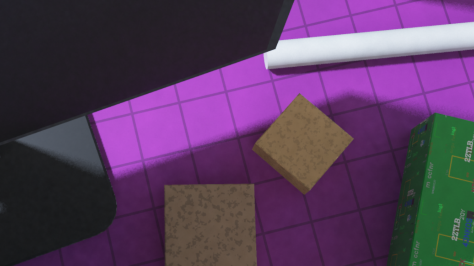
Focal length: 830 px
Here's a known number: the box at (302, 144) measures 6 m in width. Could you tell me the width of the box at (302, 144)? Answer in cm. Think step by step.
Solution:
6 m can't be right, so I'll go by the picture.
Distance from the camera ≈ 70.6 cm
Opposite edges: (275, 120), (329, 167)
Size in the image = √((329 - 275)² + (167 - 120)²) = 72 px
True size = distance from the camera · size in the image / focal length = 70.6 · 72 / 830 = 6.1 cm
